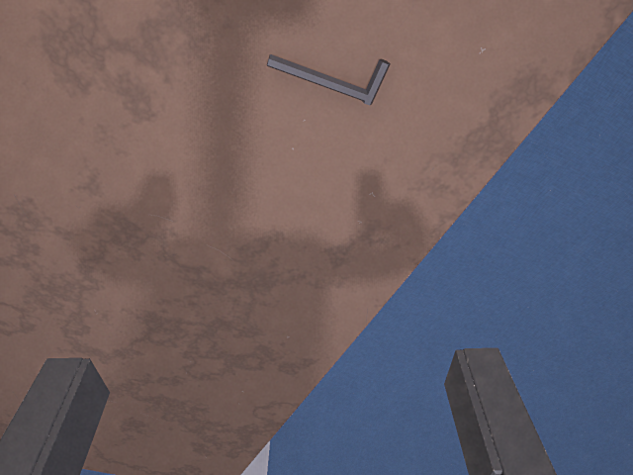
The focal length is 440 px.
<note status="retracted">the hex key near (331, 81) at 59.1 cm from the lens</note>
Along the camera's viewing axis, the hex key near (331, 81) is 29.7 cm out.
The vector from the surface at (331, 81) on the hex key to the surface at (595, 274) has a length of 148.3 cm.
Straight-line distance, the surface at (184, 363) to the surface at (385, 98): 39 cm.
